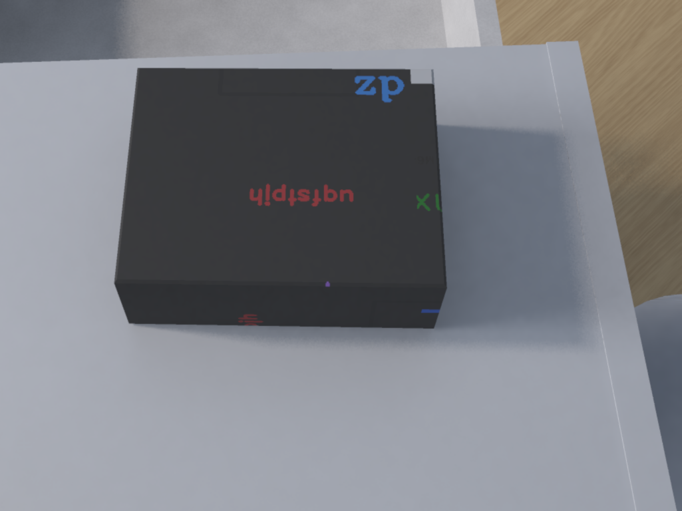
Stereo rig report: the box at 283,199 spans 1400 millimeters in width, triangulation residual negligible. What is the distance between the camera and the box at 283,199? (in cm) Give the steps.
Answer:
1400 millimeters can't be right, so I'll go by the picture.
True size ≈ 8.7 cm
Endpoints: (124, 195), (441, 199)
Size in pixels = √((441 - 124)² + (199 - 195)²) = 317 px
Focal length ≈ 990 px
Distance = focal length × true size / size in pixels = 990 × 8.7 / 317 = 27.2 cm
